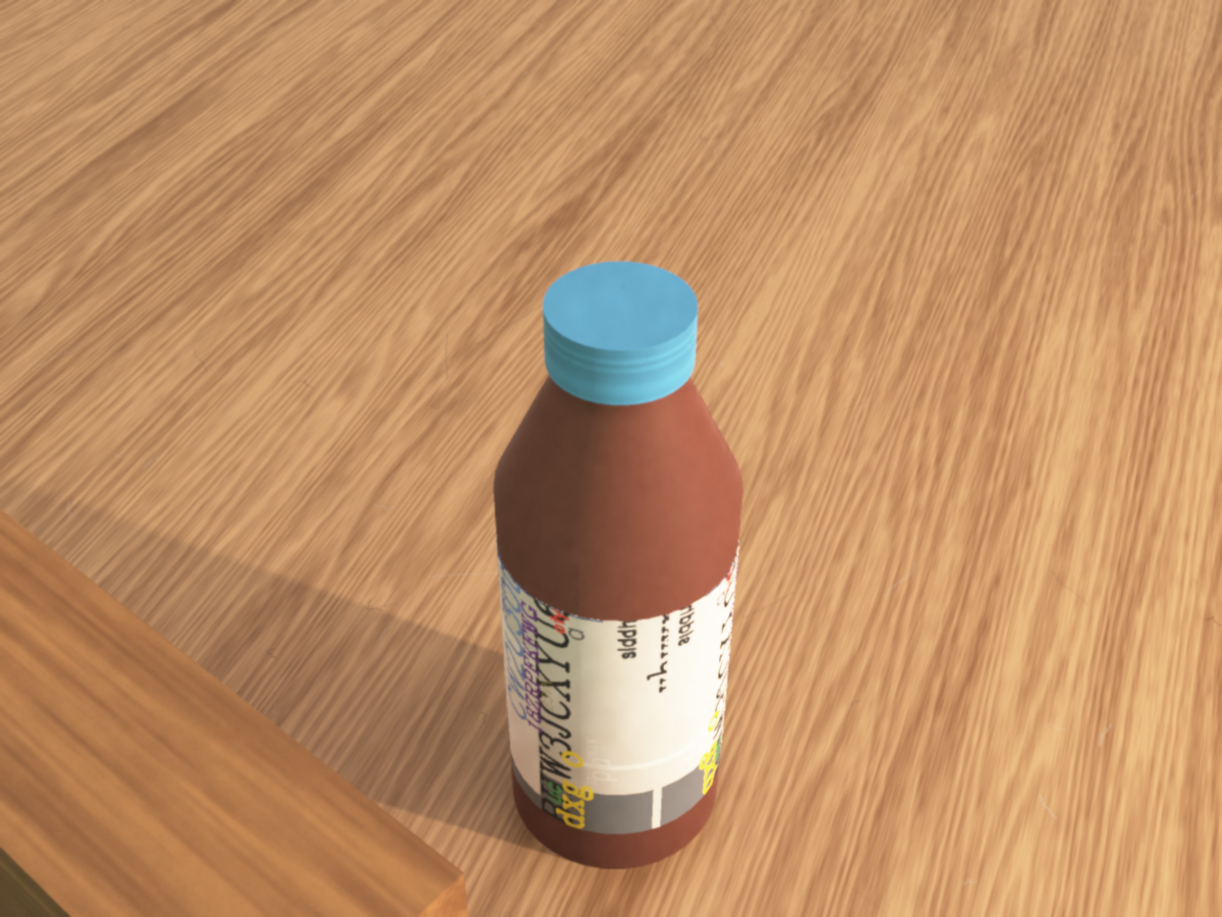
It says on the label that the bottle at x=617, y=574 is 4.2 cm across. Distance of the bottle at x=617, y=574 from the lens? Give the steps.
Real span = 4.2 cm (given)
Endpoints: (498, 571), (736, 558)
Apparent span = √((736 − 498)² + (571 − 558)²) = 238 px
Focal length ≈ 1450 px
Depth = focal length × real span / apparent span = 1450 × 4.2 / 238 = 25.6 cm
